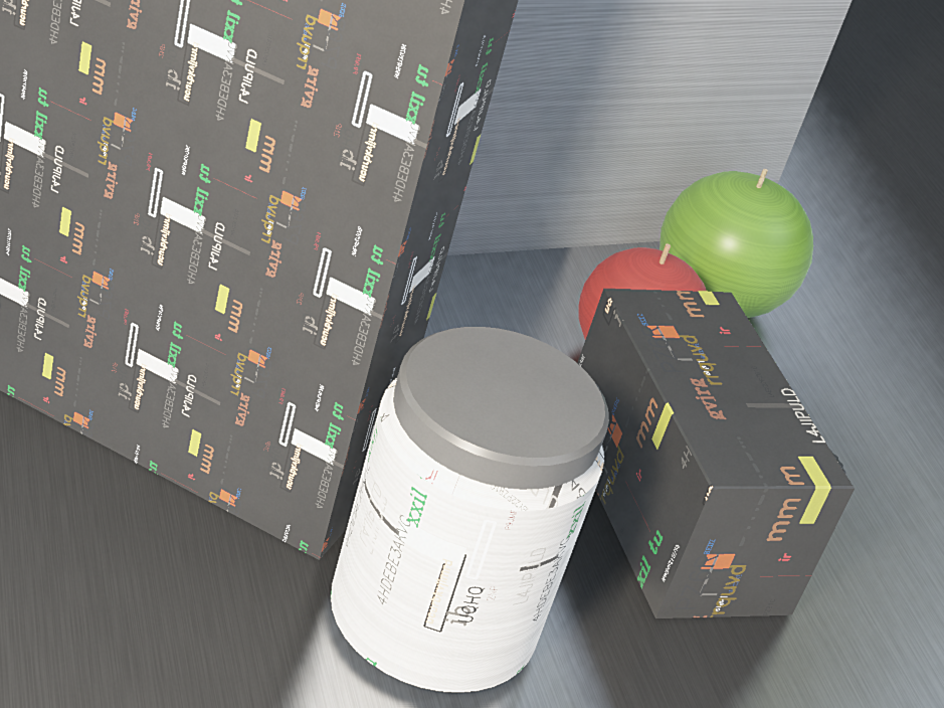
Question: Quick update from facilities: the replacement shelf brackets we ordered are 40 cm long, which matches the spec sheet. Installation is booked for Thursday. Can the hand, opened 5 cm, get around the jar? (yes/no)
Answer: No

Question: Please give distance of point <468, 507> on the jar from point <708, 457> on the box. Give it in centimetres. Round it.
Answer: About 14 cm

